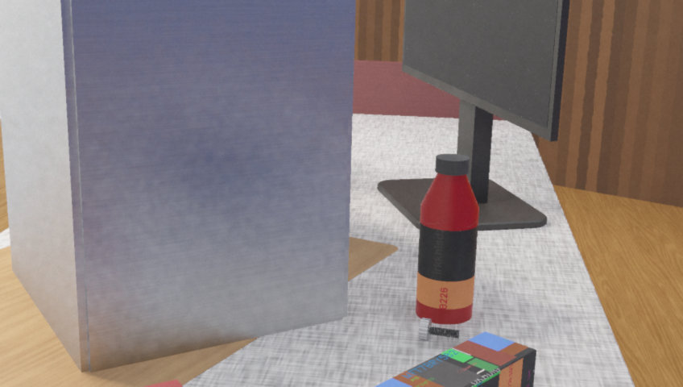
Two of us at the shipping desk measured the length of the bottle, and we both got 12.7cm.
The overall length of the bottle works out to 12.7cm.
